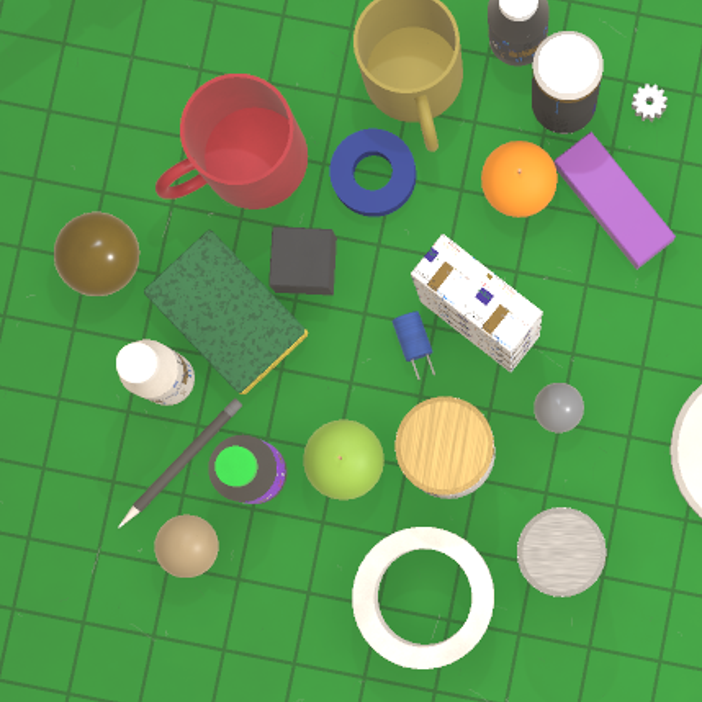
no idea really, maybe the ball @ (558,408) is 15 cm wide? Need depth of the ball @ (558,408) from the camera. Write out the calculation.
True size ≈ 3.7 cm
Edges: (537, 418), (579, 397)
Size in pixels = √((579 - 537)² + (418 - 397)²) = 47 px
Focal length ≈ 2060 px
Distance from the camera = focal length × true size / size in pixels = 2060 × 3.7 / 47 = 162.2 cm
